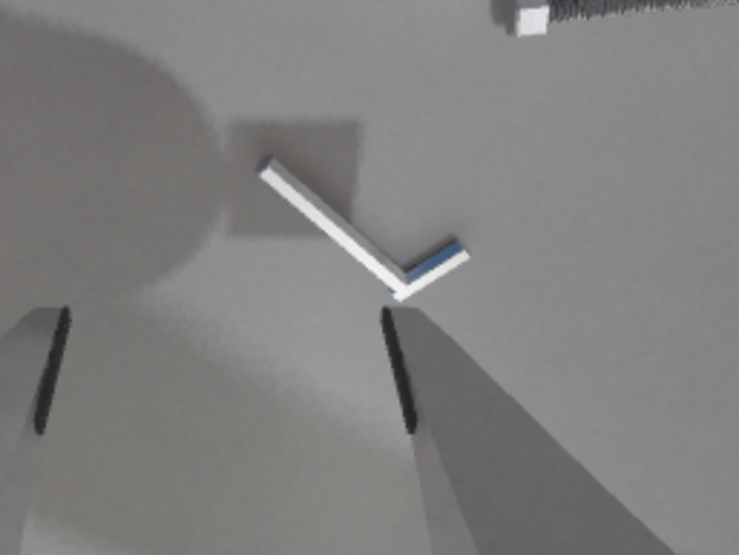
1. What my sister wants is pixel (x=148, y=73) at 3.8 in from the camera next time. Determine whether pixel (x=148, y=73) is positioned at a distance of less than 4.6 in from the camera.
no
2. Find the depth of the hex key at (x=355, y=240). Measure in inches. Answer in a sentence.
That's 7.3 in.
